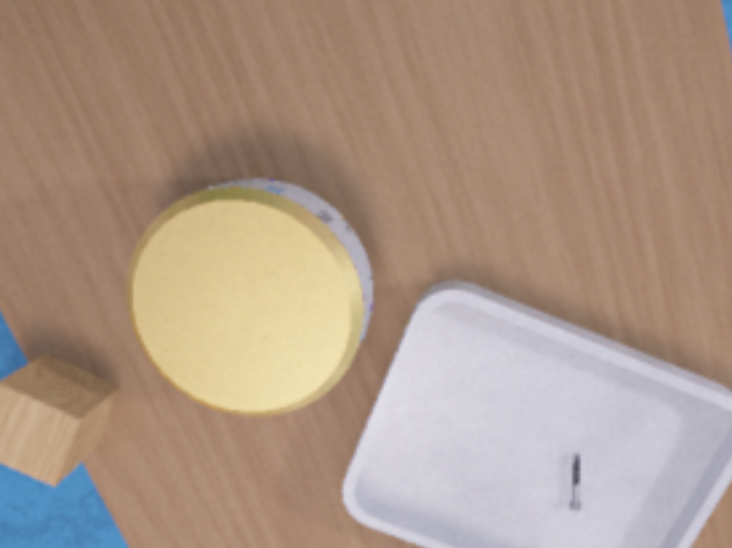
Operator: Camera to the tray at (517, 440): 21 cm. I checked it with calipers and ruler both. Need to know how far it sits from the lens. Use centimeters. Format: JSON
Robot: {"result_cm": 21}
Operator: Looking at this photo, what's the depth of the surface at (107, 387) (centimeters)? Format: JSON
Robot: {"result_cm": 22.3}
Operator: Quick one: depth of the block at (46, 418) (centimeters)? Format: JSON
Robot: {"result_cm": 20.4}
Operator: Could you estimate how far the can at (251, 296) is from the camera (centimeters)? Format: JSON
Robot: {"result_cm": 18.5}
